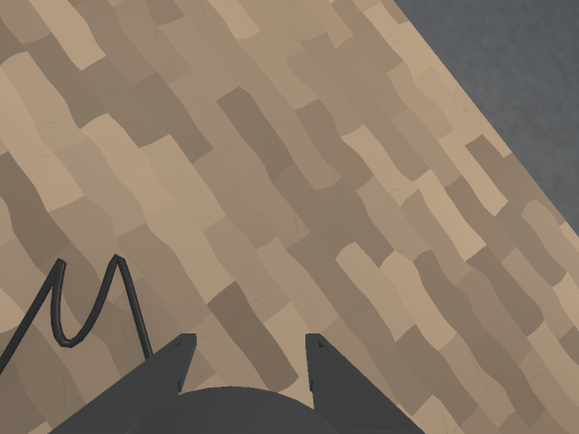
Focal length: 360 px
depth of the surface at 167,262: 24.3 cm
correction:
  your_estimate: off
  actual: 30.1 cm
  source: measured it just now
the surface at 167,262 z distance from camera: 30.1 cm
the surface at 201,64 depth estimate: 34.2 cm
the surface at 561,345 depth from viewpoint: 35.7 cm
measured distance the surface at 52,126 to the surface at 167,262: 15.3 cm
